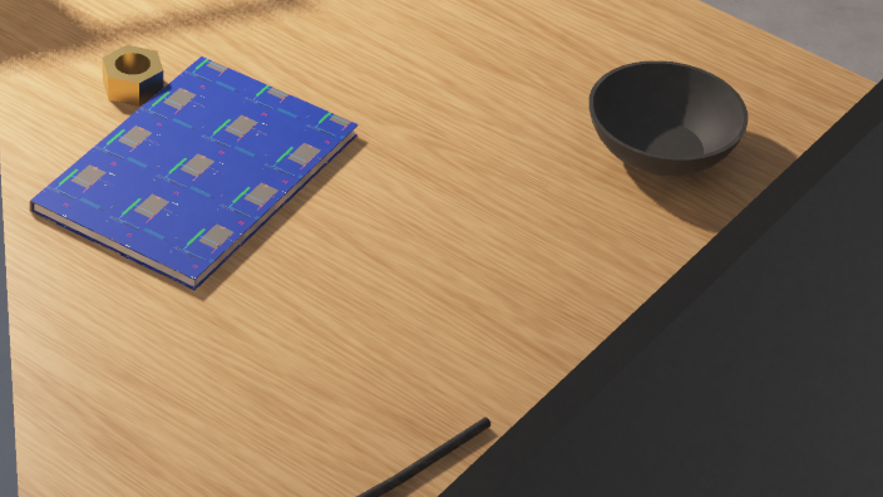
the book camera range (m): 1.62
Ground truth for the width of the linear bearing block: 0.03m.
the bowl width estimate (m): 0.1
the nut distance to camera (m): 1.71
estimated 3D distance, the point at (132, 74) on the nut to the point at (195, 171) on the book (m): 0.12
